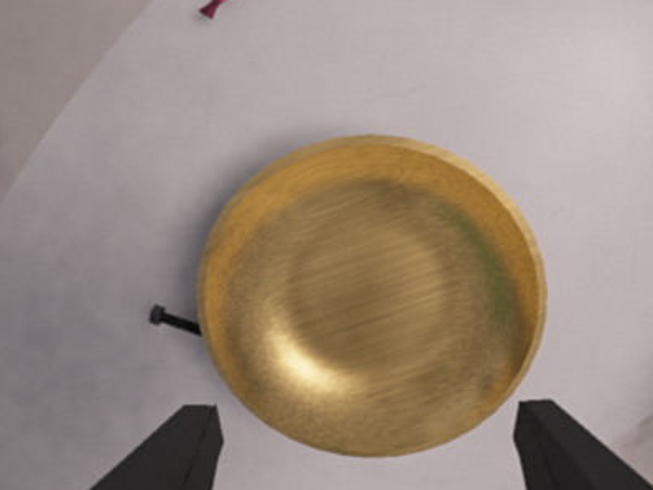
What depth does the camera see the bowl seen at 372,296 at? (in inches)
Roughly 7.3 in.
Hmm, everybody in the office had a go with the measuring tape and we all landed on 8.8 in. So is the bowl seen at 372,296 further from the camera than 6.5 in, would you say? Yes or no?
Yes.
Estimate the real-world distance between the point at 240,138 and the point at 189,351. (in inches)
Roughly 4.2 in.
